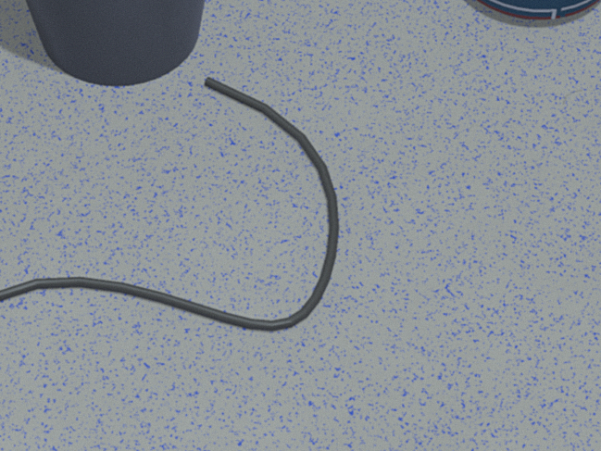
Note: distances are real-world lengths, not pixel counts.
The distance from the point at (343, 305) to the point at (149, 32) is 13 cm.
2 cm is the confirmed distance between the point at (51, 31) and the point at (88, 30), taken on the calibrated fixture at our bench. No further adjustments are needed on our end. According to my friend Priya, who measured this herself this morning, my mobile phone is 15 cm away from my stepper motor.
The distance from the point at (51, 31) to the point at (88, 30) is 2 cm.
